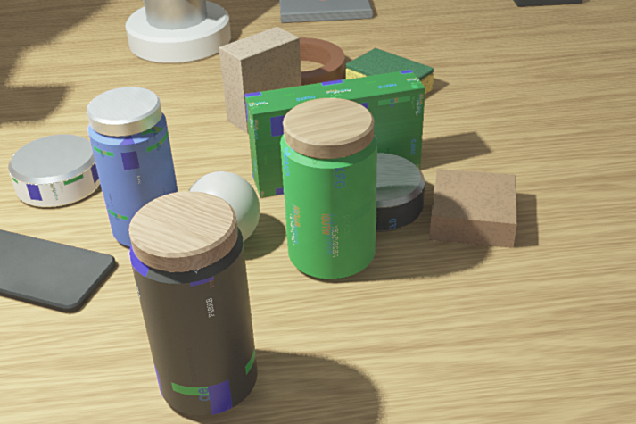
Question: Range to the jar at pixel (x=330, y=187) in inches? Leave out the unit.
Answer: 23.4

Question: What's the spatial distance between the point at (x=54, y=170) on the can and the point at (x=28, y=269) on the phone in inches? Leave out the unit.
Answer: 4.4

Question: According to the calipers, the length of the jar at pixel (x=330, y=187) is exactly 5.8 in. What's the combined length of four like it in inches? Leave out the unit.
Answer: 23.2

